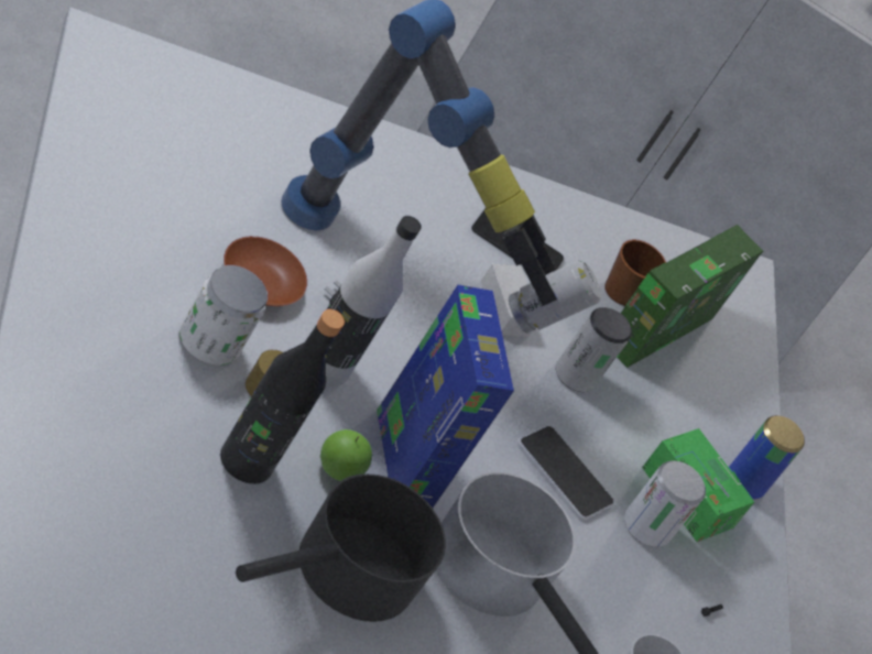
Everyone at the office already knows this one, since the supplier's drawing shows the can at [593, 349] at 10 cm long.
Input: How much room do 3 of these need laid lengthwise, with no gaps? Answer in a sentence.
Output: It works out to 30 cm.
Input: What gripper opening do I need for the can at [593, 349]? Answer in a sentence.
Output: Measured across, the can at [593, 349] comes to 5 cm.
